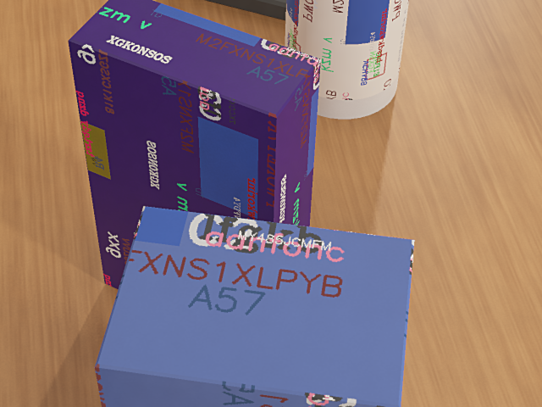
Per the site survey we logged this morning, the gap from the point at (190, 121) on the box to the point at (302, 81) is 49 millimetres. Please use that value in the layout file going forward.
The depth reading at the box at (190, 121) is 449 millimetres.
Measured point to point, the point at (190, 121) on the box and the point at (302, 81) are 49 millimetres apart.
